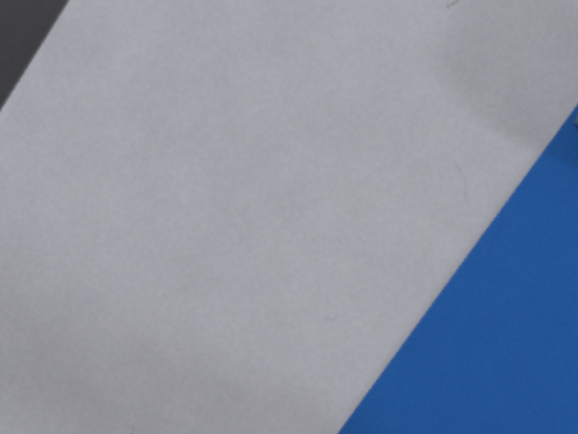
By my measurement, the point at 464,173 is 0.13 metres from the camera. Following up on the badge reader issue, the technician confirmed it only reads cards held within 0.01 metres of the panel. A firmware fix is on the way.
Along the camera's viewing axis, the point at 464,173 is 0.13 metres out.
